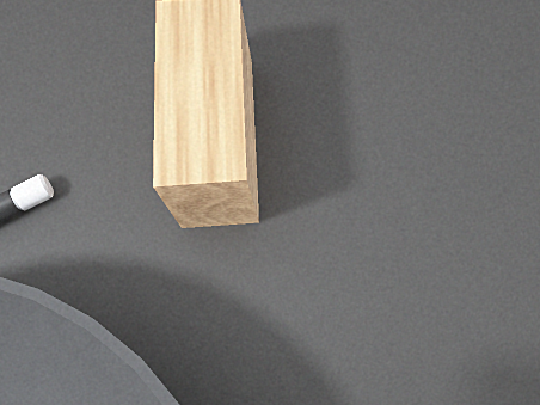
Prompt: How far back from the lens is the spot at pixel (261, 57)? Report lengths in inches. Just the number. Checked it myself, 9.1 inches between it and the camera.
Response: 9.1

